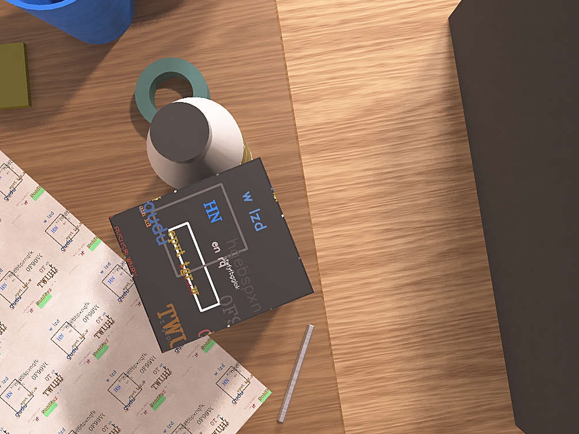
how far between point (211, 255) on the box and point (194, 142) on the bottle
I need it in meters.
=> They're about 0.064 m apart.
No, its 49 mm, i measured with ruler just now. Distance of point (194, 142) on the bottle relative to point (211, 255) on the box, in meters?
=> That's given as 0.049 m.
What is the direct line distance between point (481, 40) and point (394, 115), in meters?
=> Straight line: 0.176 m.
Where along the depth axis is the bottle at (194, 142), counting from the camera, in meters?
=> The camera is 0.255 m from the bottle at (194, 142).
